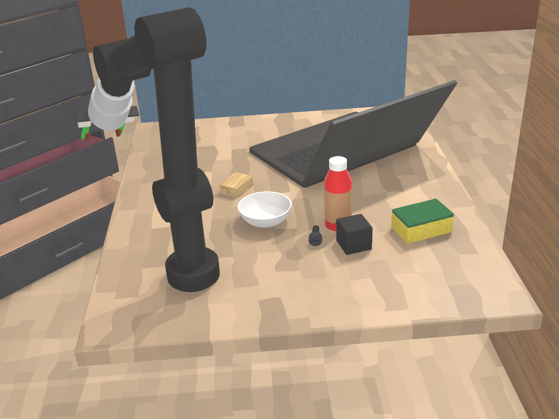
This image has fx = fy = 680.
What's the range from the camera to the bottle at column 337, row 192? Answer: 114.3 cm
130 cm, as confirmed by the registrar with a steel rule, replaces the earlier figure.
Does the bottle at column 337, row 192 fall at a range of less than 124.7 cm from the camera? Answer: no
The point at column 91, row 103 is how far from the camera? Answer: 132 cm
